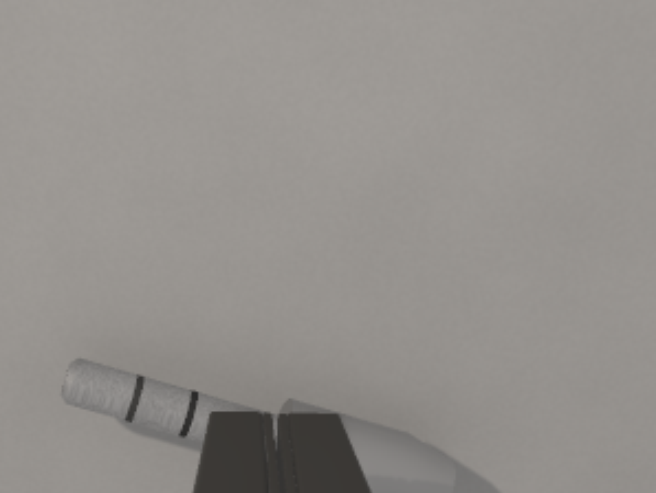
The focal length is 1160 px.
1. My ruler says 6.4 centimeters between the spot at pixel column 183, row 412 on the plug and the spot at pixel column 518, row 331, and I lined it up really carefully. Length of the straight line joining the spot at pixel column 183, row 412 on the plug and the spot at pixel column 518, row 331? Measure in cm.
6.4 centimeters.
